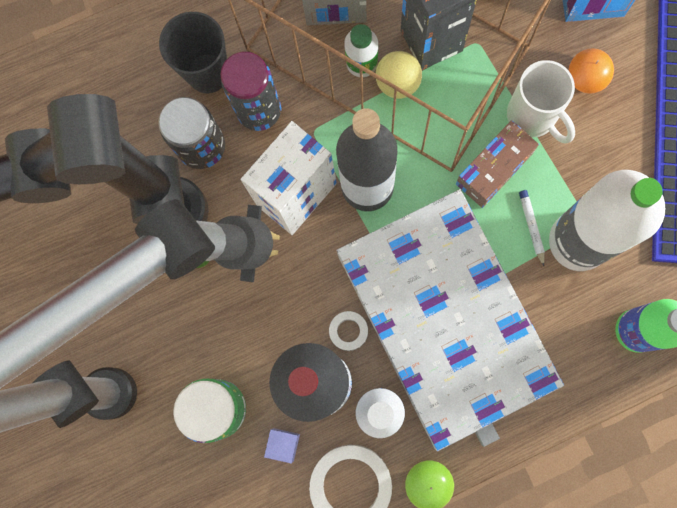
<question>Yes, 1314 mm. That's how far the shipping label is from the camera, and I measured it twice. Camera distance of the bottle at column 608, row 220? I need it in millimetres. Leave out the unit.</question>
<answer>965</answer>
